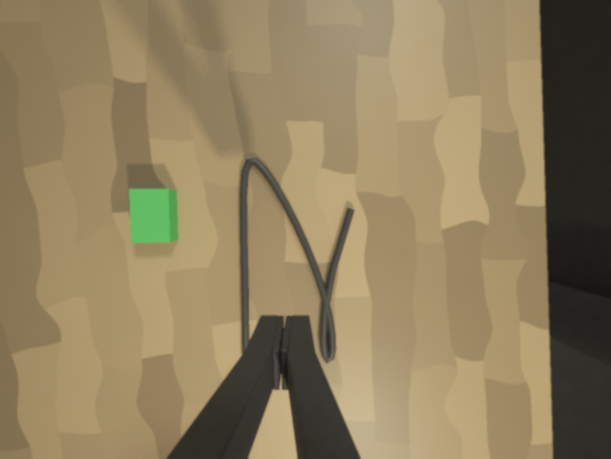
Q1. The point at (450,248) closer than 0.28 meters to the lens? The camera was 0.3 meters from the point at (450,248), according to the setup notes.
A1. No

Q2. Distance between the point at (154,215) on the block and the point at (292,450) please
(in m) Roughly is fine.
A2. 0.24 meters

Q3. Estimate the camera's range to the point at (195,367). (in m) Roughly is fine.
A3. 0.29 meters

